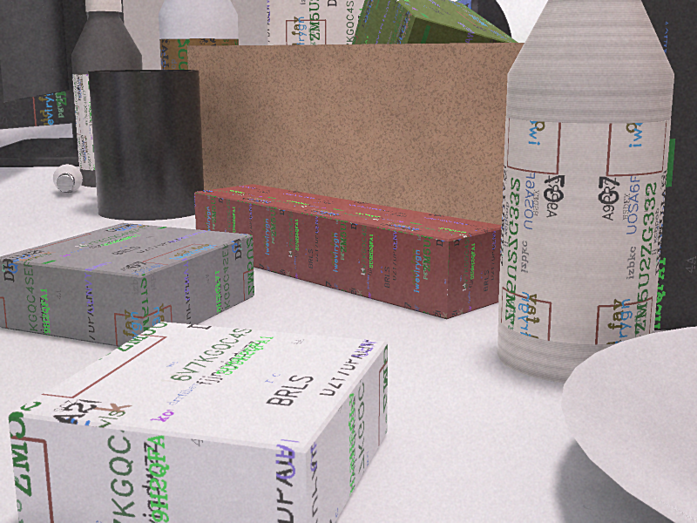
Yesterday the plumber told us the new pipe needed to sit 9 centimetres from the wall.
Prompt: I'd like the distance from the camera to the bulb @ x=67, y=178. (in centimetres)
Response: 71.1

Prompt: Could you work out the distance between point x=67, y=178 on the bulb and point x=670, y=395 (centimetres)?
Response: 56.1

